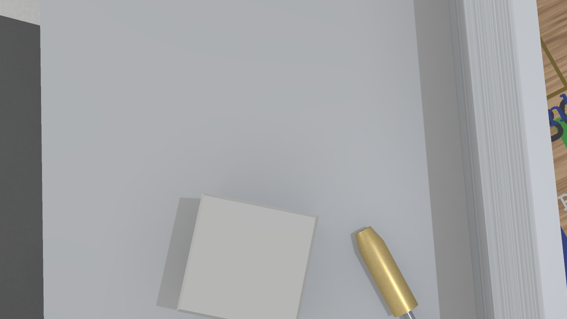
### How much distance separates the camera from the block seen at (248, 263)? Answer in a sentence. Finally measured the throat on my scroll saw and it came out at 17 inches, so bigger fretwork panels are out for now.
The distance from the camera to the block seen at (248, 263) is 8.8 inches.

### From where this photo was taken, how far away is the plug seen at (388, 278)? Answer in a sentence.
In camera coordinates, the plug seen at (388, 278) has a depth of 9.9 inches.

